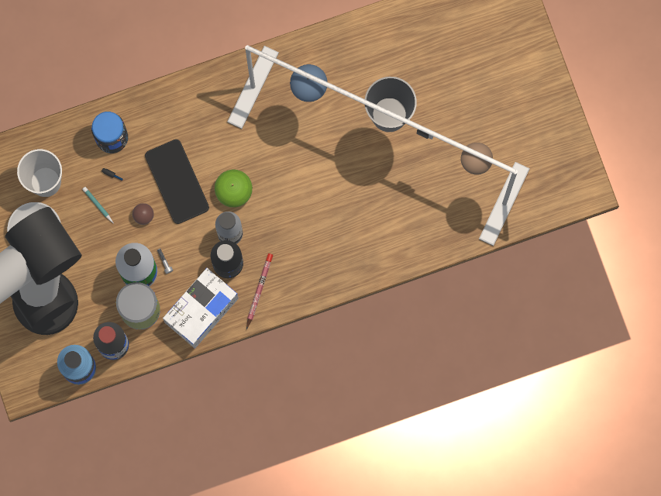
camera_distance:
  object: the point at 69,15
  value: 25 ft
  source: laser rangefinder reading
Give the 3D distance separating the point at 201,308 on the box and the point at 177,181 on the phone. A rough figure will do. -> 1 ft
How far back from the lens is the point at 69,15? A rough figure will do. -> 25 ft
